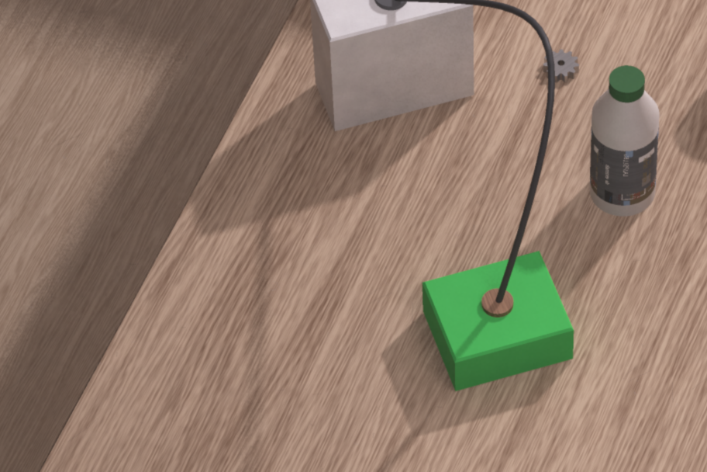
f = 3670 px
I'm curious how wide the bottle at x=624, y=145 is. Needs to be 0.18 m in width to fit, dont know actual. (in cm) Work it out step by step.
Depth ≈ 310.0 cm
Edge pixels: (590, 139), (657, 142)
Span in pixels = √((657 − 590)² + (142 − 139)²) = 67 px
Real span = depth × span in pixels ÷ focal length = 310.0 × 67 ÷ 3670 = 5.7 cm
